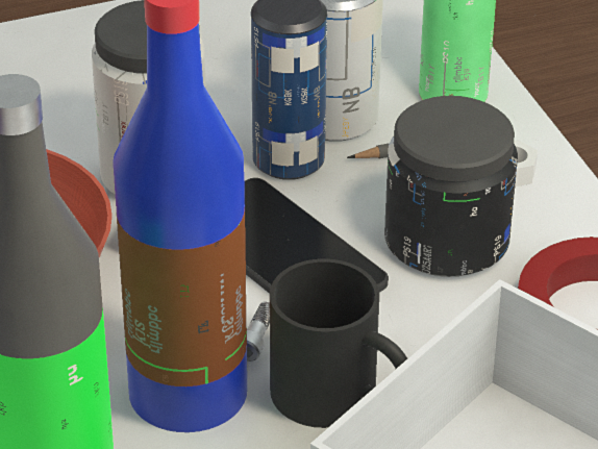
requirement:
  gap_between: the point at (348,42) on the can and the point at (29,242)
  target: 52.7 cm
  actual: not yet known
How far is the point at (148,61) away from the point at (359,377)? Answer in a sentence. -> A string stretched from the point at (148,61) to the point at (359,377) would measure 25.5 cm.
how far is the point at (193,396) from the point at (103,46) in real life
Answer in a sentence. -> Taking depth into account, the point at (103,46) and the point at (193,396) are 26.6 cm apart.
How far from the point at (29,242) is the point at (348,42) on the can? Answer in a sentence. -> From the point at (348,42) on the can to the point at (29,242) it is 43.7 cm.
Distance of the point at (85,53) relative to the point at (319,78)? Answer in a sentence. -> Going straight from the point at (319,78) to the point at (85,53) covers 25.2 cm.
